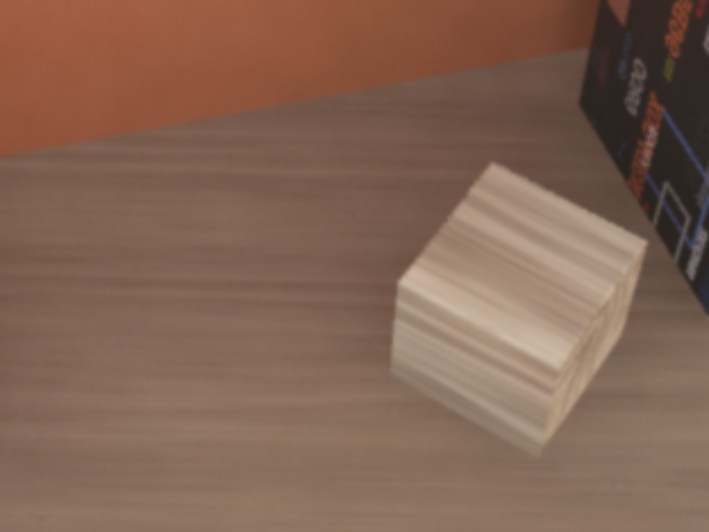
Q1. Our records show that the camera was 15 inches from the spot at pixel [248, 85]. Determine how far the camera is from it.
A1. It's 15 inches away.

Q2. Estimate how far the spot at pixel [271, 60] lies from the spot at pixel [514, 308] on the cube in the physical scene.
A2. I get 3.4 inches.

